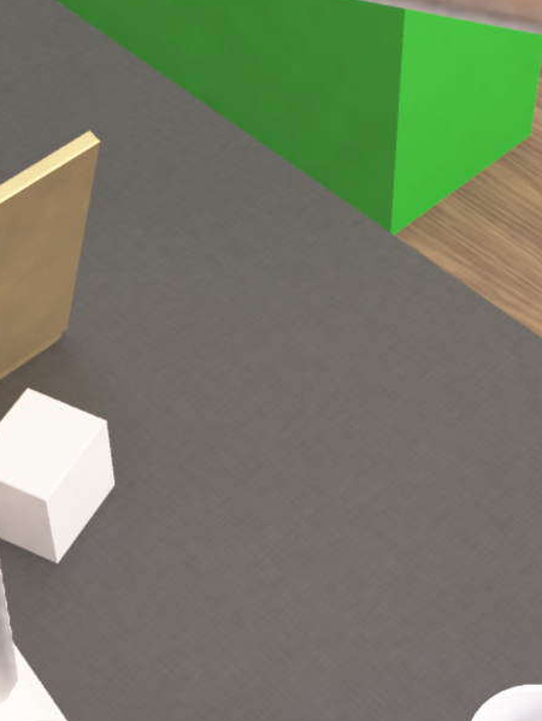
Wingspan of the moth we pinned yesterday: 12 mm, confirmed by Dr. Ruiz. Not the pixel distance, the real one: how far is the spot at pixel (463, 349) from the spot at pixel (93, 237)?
I get 248 mm.
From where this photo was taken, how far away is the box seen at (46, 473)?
It's roughly 913 mm from the lens.
